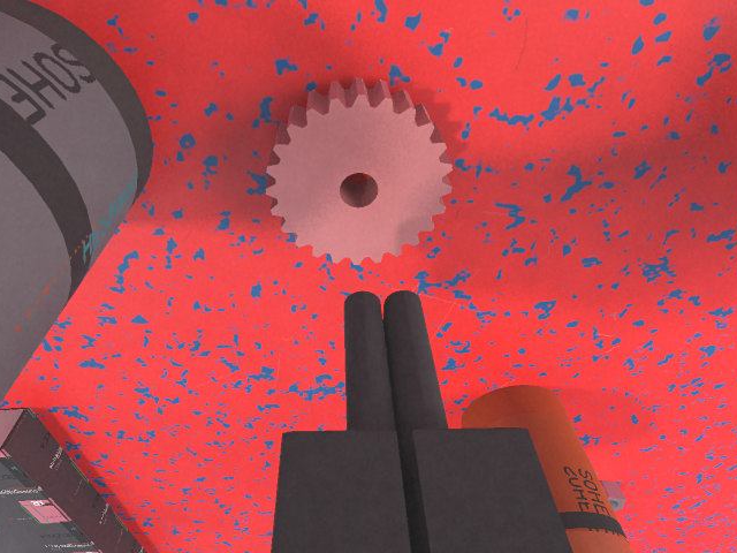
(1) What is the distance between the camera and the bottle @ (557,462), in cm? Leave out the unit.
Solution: 19.1
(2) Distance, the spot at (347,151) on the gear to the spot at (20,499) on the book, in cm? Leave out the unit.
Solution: 24.1
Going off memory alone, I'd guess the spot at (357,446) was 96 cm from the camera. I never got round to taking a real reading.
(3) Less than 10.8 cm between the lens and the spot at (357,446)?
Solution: Yes.
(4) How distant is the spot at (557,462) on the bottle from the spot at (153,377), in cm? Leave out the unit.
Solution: 17.6
